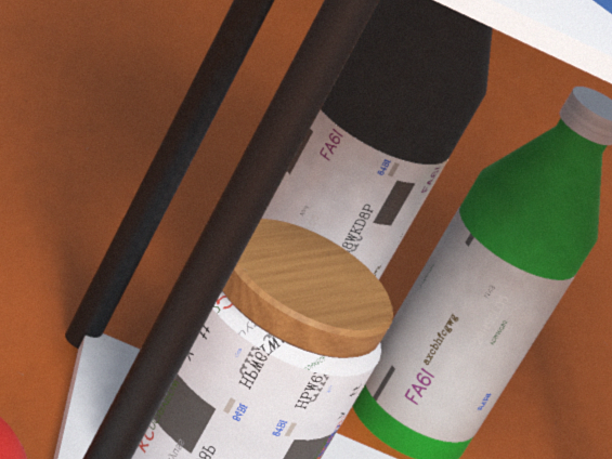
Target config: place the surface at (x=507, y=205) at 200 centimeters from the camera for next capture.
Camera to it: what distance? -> 106.5 centimeters
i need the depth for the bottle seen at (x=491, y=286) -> 107.6 centimeters
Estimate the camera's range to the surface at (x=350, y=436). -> 111.1 centimeters
